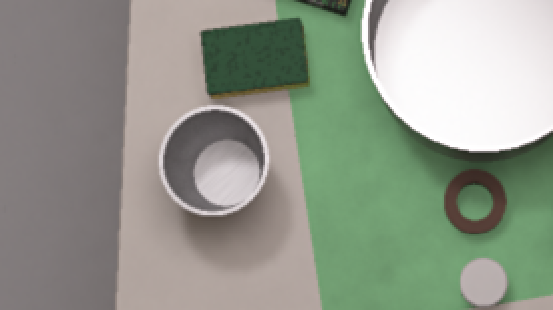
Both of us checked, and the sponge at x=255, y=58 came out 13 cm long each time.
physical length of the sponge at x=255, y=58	13 cm
